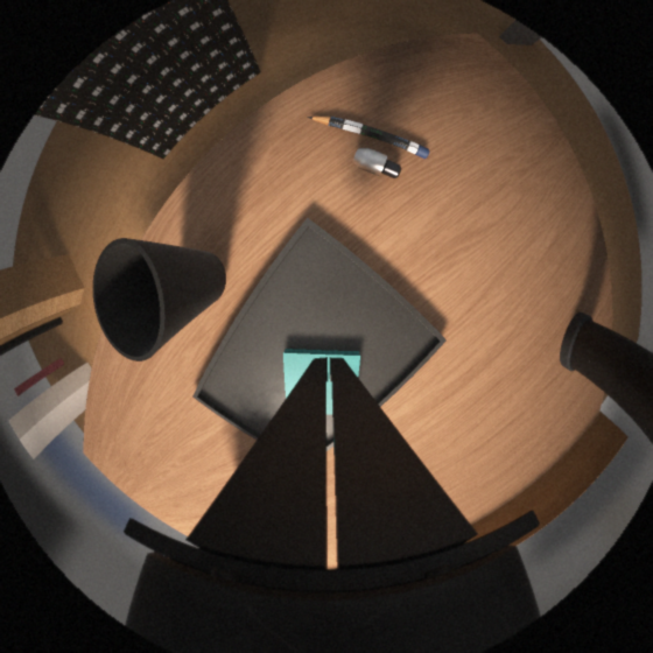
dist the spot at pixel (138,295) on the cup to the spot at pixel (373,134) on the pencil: 0.22m
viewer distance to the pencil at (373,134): 0.13m
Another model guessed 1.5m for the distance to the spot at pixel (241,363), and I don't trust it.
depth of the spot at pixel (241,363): 0.2m
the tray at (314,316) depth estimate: 0.18m
